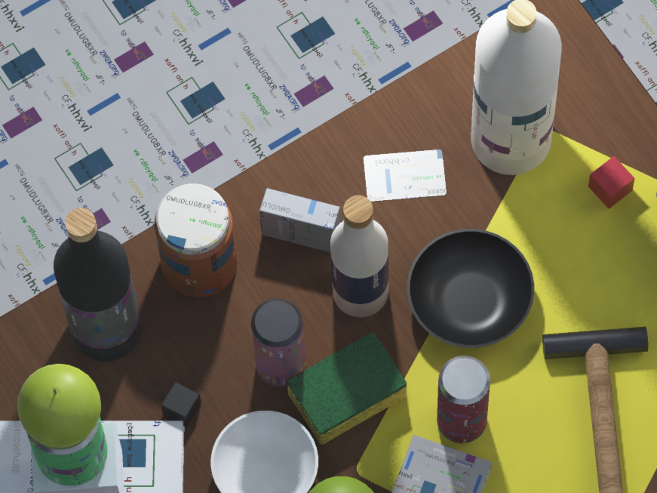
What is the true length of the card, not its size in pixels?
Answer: 8 centimetres
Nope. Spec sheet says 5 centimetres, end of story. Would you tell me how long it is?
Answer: 5 centimetres
